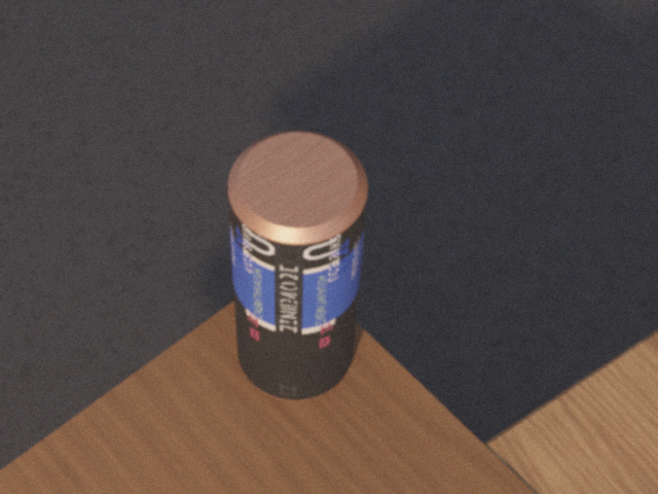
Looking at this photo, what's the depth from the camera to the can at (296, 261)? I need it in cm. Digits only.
48.9
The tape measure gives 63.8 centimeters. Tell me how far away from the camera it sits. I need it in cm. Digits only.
63.8
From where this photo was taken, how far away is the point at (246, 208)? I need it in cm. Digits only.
63
